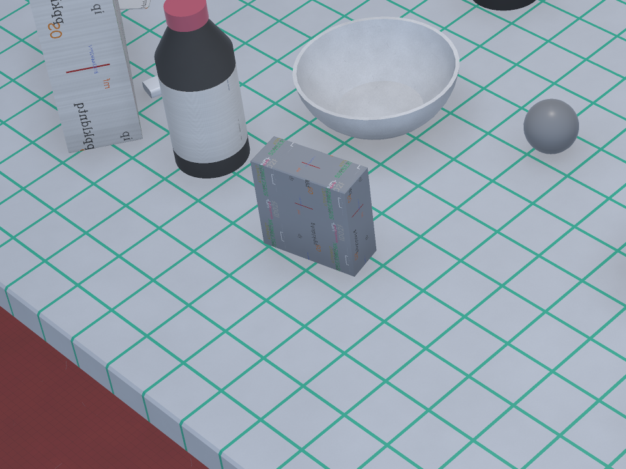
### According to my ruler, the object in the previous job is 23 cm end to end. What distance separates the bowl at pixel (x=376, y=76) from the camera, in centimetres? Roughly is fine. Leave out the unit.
134

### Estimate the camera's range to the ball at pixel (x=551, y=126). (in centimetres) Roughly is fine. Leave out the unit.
124

